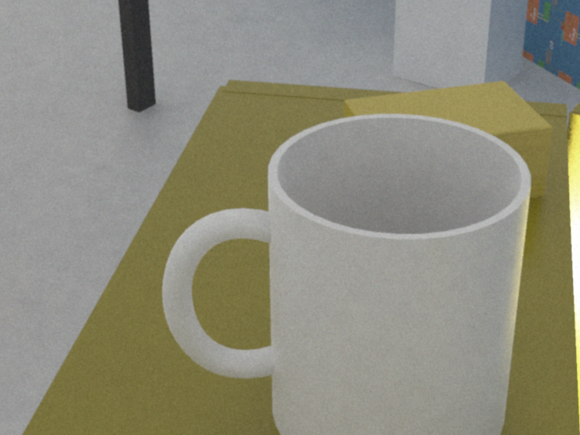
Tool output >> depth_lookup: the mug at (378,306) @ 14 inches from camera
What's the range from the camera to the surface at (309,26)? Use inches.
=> The camera is 167.8 inches from the surface at (309,26).
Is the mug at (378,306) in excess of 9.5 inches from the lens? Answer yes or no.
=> Yes
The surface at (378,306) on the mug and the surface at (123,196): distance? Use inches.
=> It comes to 113.4 inches.
